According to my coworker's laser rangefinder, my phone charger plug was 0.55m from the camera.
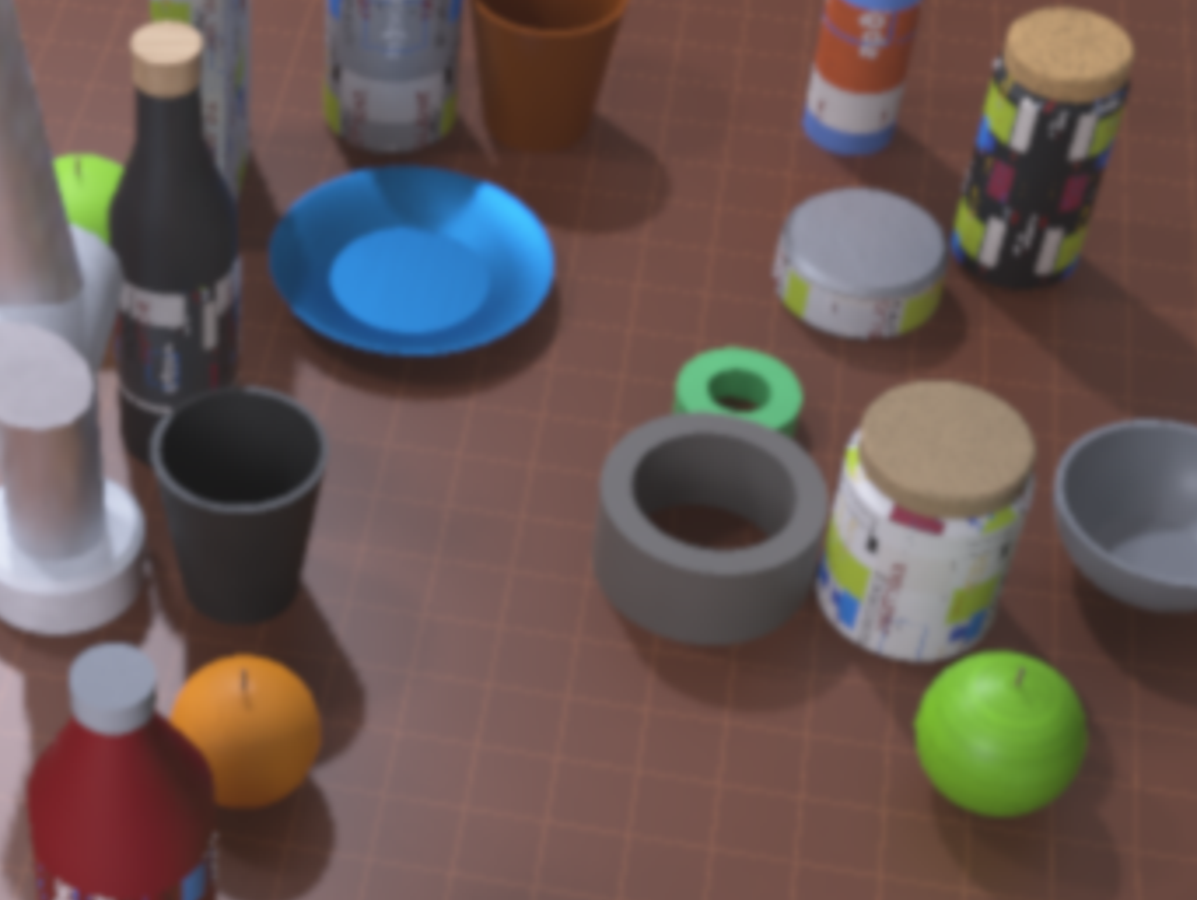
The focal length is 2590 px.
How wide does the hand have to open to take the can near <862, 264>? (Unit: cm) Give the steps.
Depth ≈ 131.3 cm
Opposite edges: (782, 248), (944, 280)
Span in pixels = √((944 − 782)² + (280 − 248)²) = 165 px
Physical span = depth × span in pixels ÷ focal length = 131.3 × 165 ÷ 2590 = 8.4 cm
